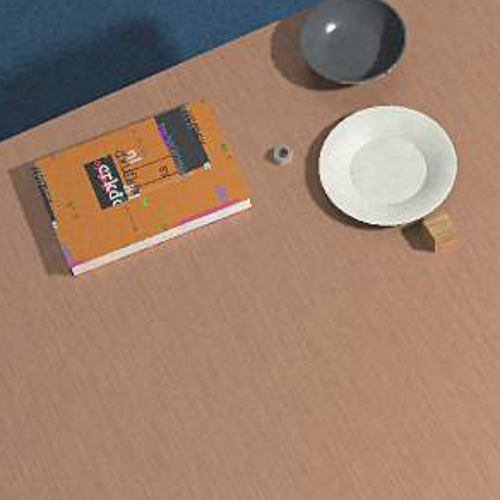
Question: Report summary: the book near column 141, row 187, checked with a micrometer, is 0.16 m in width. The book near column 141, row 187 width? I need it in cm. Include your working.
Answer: Actual span: about 16.0 cm (from the question)
So the width is 16.0 cm.
